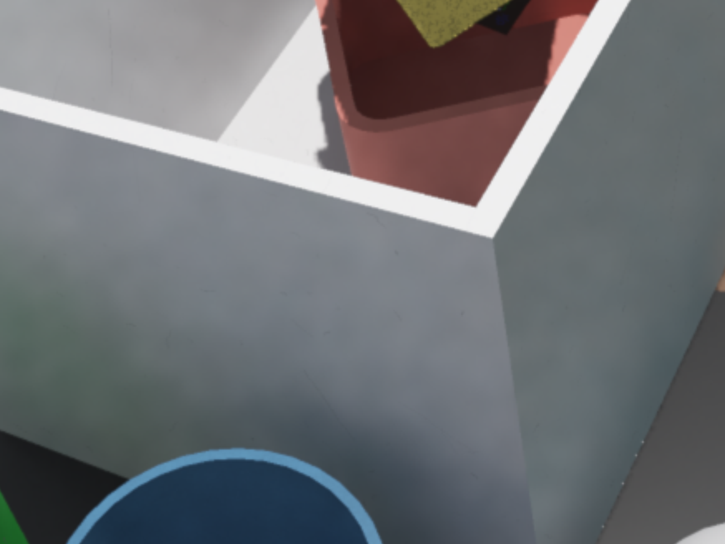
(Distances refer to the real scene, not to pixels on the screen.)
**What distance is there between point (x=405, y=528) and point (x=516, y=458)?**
7 centimetres

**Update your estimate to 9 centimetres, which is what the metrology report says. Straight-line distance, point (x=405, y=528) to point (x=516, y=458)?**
9 centimetres

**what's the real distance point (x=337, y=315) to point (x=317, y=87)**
34 centimetres

